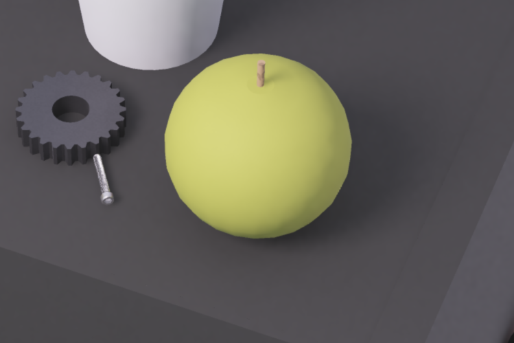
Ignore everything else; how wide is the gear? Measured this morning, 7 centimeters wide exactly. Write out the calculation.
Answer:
Physical size ~ 7.0 cm (given)
Answer: 7.0 cm
